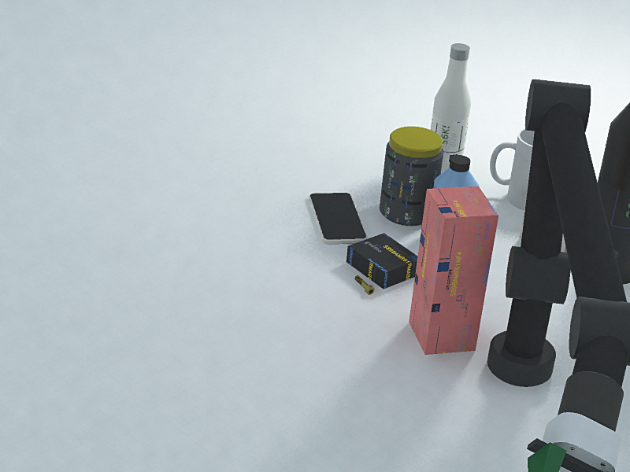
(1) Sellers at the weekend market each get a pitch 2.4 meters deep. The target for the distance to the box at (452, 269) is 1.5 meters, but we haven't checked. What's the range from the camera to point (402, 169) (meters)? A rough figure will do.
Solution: About 1.9 meters.
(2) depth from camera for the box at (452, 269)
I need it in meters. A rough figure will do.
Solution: The camera is 1.6 meters from the box at (452, 269).
